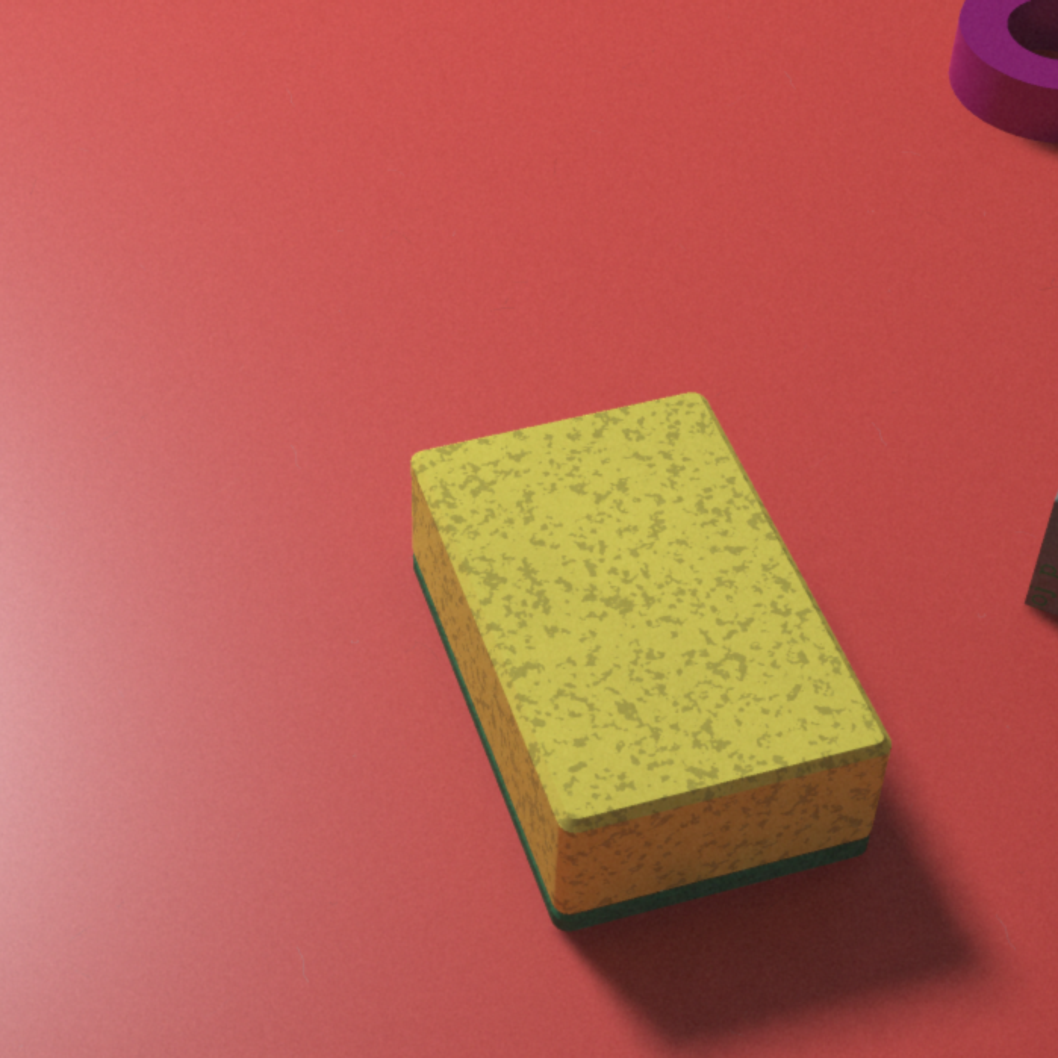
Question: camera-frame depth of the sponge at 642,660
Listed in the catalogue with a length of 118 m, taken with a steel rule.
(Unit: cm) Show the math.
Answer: 118 m can't be right, so I'll go by the picture.
Real size ≈ 11.8 cm
Edge pixels: (560, 421), (742, 886)
Apparent size = √((742 − 560)² + (886 − 421)²) = 499 px
Focal length ≈ 2260 px
Distance = focal length × real size ÷ apparent size = 2260 × 11.8 ÷ 499 = 53.4 cm
